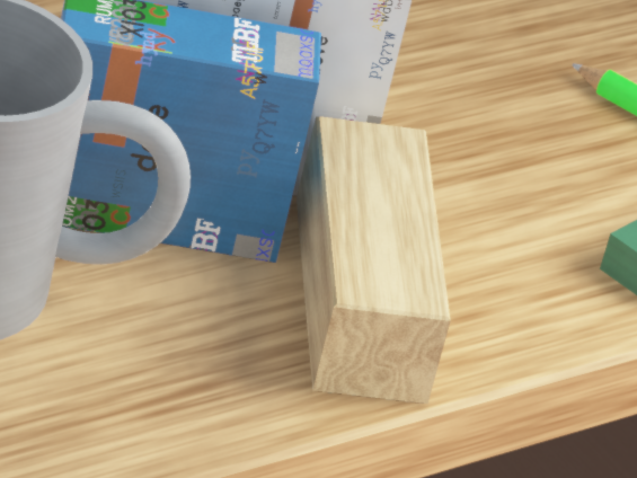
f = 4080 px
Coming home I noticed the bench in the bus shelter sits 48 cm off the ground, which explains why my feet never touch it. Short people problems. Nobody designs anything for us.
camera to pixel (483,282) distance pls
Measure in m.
1.35

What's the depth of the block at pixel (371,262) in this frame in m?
1.29

